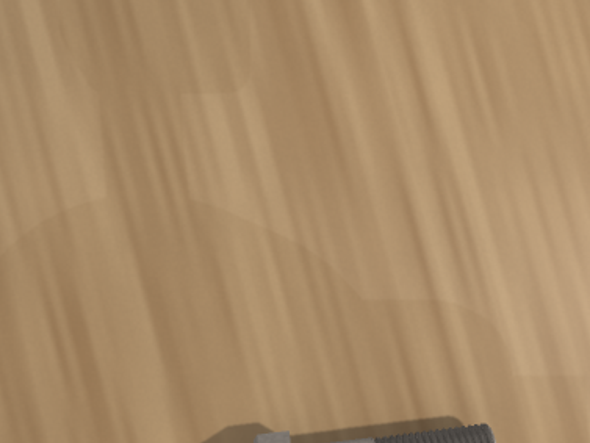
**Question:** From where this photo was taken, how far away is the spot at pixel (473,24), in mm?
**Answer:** 129

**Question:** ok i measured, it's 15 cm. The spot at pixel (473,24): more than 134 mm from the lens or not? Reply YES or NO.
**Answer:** YES

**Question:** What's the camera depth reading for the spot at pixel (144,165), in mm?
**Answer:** 143

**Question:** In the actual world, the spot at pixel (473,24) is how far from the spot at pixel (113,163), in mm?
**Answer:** 92

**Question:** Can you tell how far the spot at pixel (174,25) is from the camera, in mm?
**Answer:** 146

